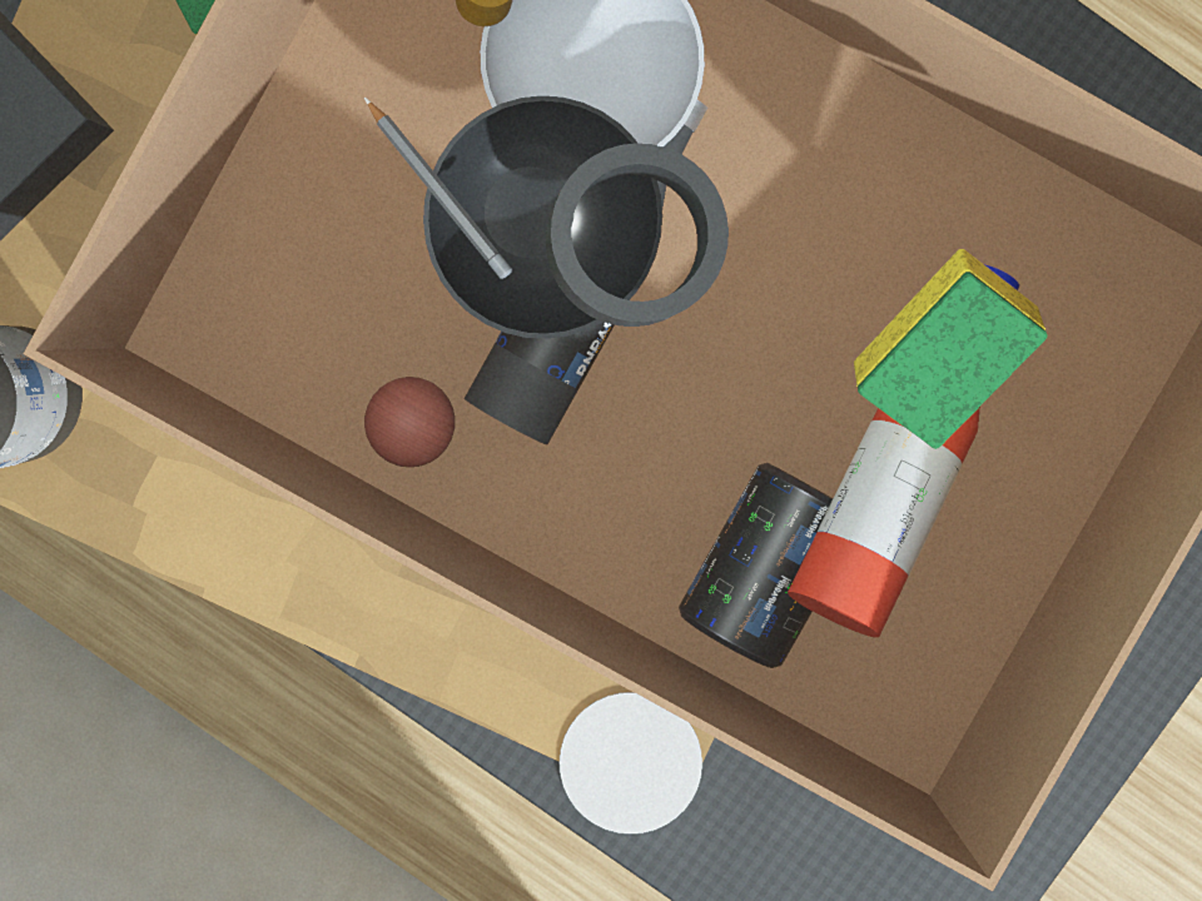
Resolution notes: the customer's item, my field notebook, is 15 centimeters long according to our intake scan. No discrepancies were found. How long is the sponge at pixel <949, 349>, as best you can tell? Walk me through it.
Depth ≈ 122.3 cm
Edges: (889, 414), (1010, 285)
Size in the image = √((1010 − 889)² + (414 − 285)²) = 177 px
Focal length ≈ 2170 px
Actual size = depth × size in the image ÷ focal length = 122.3 × 177 ÷ 2170 = 10.0 cm
